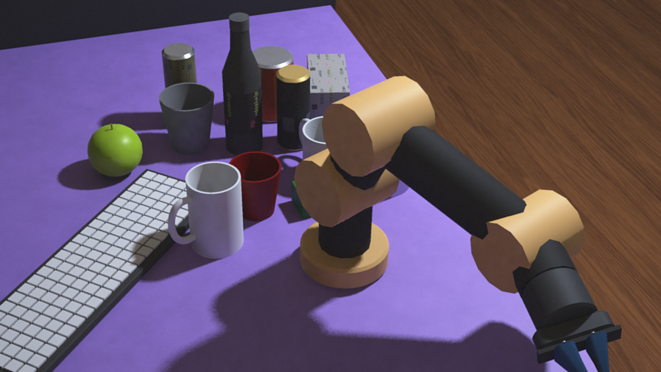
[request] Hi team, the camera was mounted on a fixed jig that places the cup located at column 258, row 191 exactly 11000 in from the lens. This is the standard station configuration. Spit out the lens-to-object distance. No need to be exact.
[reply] I think there's been a mix-up: it looks like 54 in, not 11000 in.
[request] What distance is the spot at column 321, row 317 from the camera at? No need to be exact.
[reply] 50 in
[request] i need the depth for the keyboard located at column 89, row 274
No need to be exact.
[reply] 51 in
